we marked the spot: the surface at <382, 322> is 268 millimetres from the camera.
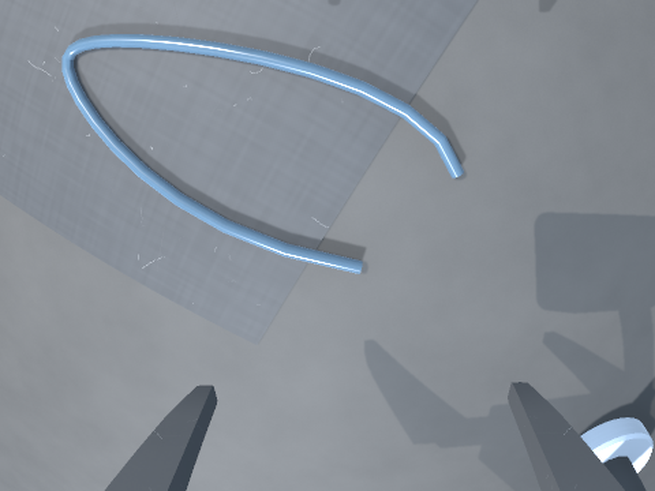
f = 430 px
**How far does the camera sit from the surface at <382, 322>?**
268 millimetres

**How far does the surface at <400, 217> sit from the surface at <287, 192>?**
65 millimetres

